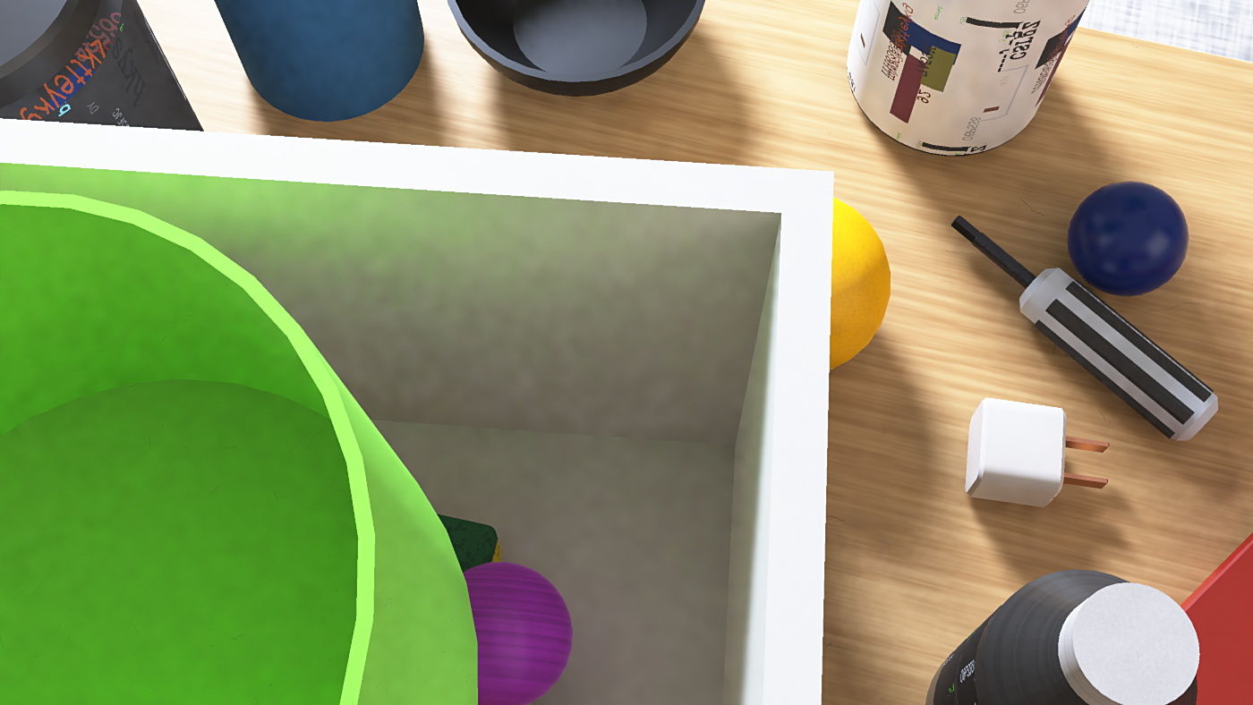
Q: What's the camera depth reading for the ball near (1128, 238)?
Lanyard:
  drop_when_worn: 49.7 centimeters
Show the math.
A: Real span ≈ 3.9 cm
Endpoints: (1068, 238), (1189, 238)
Apparent span = 1189 - 1068 = 121 px
Focal length ≈ 1470 px
Depth = focal length · real span / apparent span = 1470 · 3.9 / 121 = 47.4 cm
